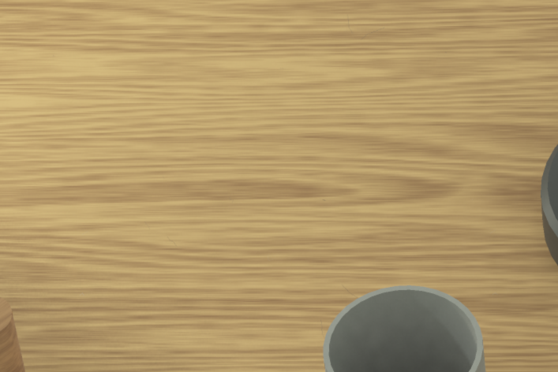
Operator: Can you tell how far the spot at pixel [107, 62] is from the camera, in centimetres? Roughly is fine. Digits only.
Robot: 249
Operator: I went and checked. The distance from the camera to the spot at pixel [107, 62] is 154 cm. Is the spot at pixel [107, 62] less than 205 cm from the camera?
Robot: Yes.
